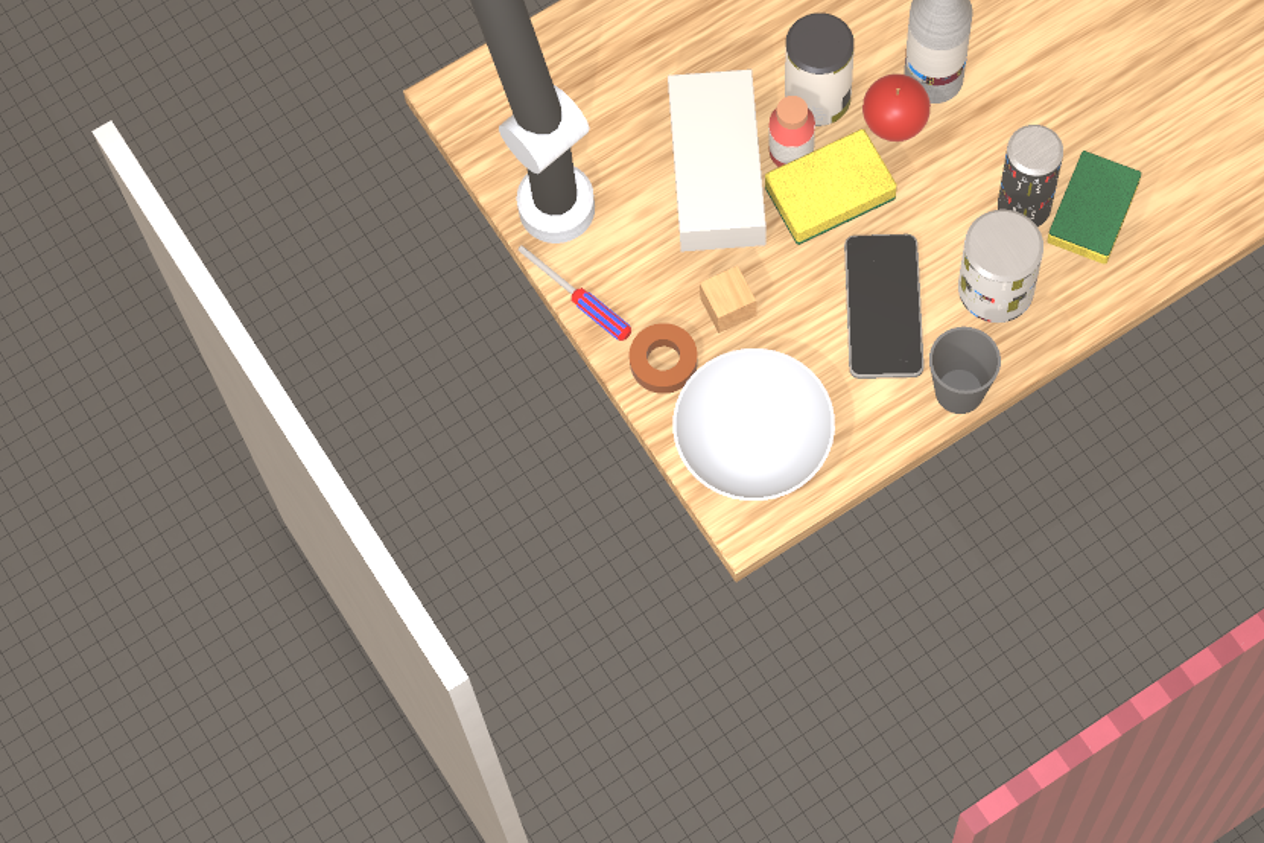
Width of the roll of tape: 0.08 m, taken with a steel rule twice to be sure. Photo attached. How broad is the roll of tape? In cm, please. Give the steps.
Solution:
True span = 8.0 cm (from the question)
No estimate is needed, so the answer is 8.0 cm.
